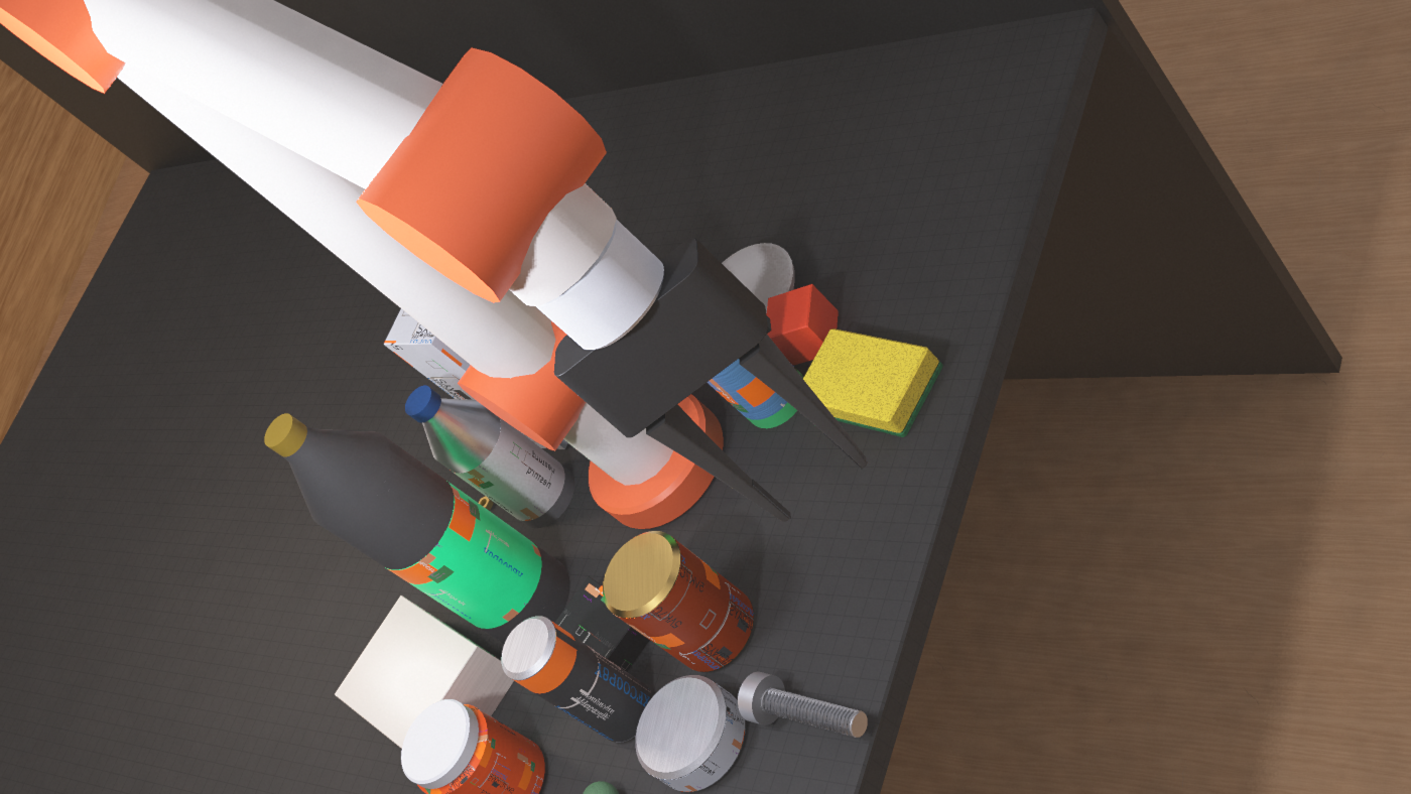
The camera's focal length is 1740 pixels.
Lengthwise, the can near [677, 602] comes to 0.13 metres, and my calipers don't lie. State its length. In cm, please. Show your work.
True size = 13.0 cm (as stated)
There's nothing to calculate: the length is 13.0 cm.
